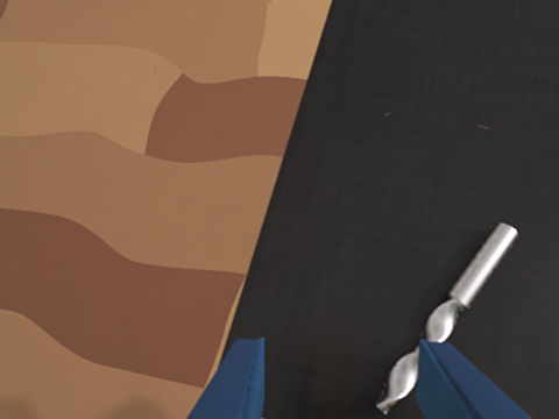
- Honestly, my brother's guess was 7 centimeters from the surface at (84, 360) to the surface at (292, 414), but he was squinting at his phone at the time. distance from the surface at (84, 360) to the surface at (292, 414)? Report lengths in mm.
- 81 millimetres
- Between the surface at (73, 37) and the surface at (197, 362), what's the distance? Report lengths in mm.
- 178 millimetres
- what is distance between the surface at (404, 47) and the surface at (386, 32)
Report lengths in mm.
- 13 millimetres
